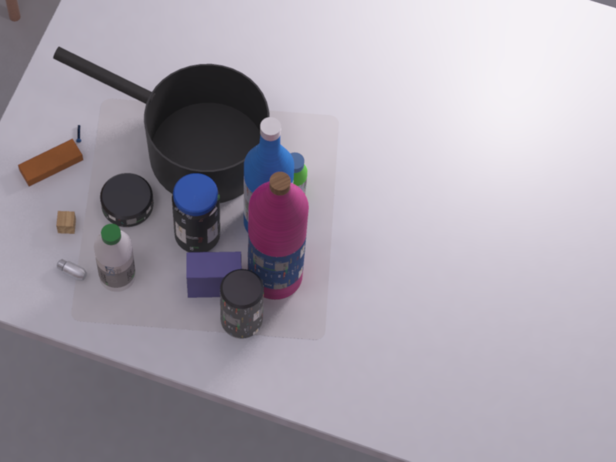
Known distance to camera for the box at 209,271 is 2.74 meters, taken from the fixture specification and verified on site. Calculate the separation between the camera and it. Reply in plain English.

The answer is 2.74 meters.

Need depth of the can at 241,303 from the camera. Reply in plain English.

The depth is 2.66 meters.

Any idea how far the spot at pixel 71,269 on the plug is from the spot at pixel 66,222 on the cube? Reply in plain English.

It comes to 0.09 meters.

